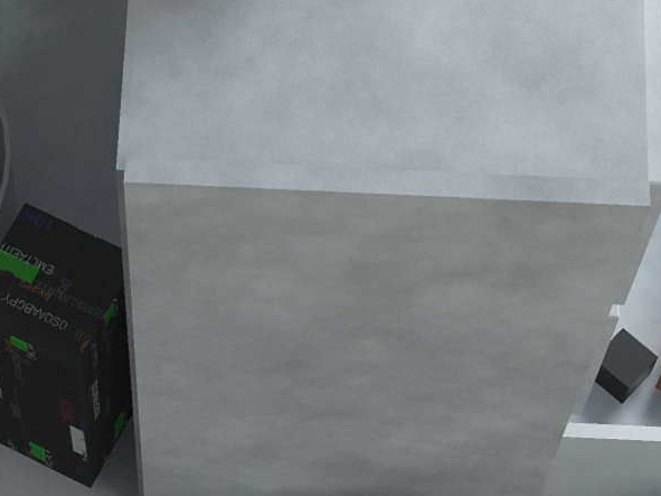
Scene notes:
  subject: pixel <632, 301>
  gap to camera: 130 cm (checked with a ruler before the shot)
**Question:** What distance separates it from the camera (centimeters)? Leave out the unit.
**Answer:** 130

